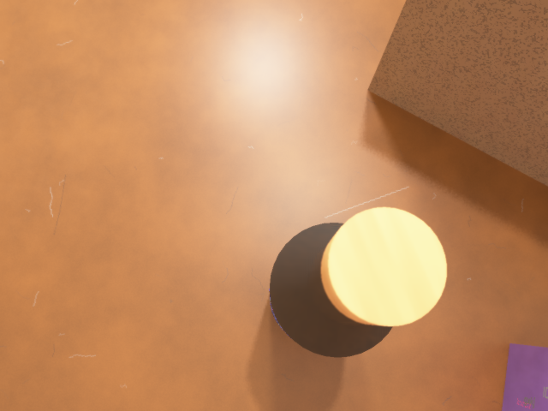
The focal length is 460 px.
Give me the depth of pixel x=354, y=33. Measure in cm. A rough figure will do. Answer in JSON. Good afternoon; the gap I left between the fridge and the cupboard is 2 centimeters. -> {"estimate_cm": 39}
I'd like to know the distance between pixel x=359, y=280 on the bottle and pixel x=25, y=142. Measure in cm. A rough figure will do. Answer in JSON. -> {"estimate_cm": 34}
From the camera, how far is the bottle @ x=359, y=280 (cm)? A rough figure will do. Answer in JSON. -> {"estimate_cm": 11}
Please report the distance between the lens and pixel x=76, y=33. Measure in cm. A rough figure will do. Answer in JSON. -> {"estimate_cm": 39}
